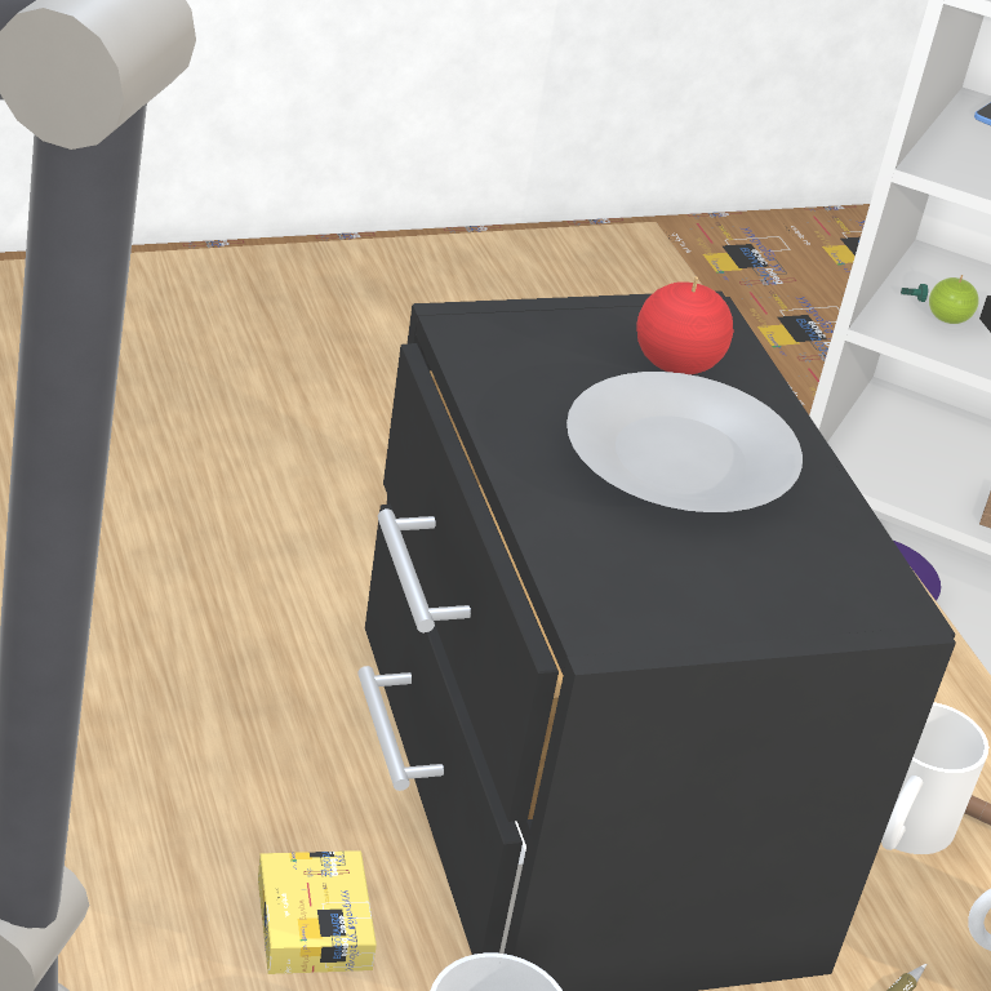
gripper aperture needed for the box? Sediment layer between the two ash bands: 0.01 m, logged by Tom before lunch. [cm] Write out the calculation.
Distance from the camera ≈ 126.4 cm
Endpoints: (262, 913), (369, 910)
Size in pixels = sqrt((369 - 262)^2 + (913 - 910)^2) = 107 px
Focal length ≈ 1970 px
True size = distance from the camera * size in pixels / focal length = 126.4 * 107 / 1970 = 6.9 cm
